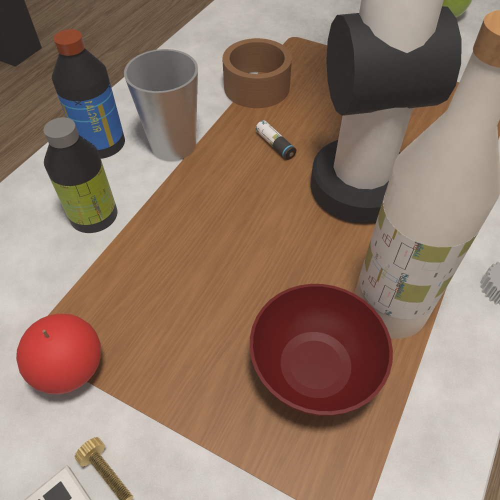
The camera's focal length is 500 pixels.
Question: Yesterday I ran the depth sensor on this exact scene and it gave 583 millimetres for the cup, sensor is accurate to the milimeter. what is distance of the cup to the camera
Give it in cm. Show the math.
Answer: Distance ≈ 58.3 cm (your figure)
No estimate is needed, so the answer is 58.3 cm.
